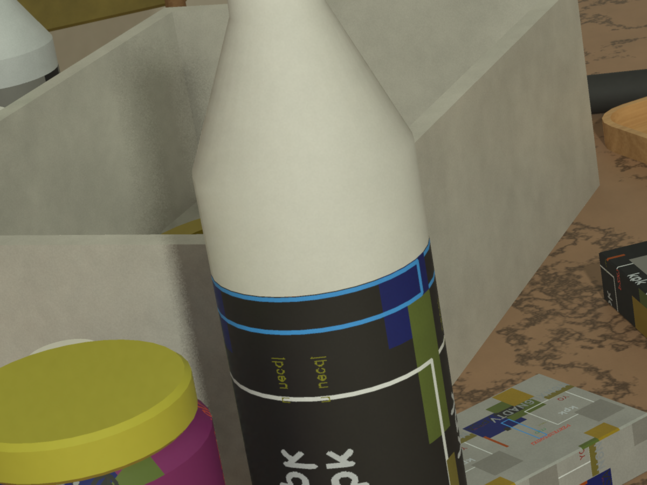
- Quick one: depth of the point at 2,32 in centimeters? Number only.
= 115.7
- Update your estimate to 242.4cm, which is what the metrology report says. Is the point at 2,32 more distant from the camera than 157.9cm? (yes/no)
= Yes
